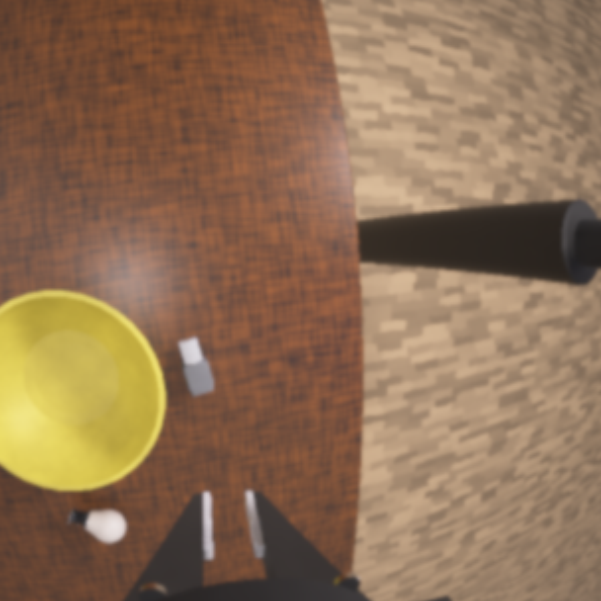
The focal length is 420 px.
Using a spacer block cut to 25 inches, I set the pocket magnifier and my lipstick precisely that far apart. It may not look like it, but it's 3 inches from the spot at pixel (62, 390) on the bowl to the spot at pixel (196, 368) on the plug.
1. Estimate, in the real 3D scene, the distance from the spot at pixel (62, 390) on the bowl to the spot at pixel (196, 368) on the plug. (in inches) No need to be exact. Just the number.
3
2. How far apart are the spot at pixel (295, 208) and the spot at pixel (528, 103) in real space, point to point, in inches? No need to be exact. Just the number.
46
